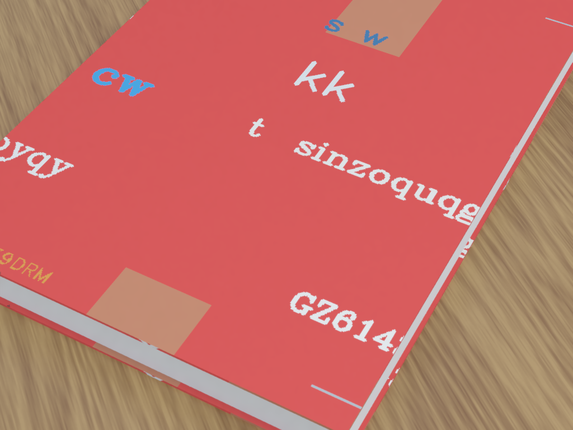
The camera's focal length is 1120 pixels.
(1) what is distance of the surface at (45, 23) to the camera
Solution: 44.3 cm
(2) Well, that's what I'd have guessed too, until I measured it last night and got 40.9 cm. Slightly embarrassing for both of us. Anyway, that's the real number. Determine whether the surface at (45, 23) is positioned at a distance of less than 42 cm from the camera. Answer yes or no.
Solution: Yes
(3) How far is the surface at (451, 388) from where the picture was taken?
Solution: 30.1 cm
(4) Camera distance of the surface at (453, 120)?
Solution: 35.2 cm
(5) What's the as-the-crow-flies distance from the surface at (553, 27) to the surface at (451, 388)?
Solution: 14.7 cm
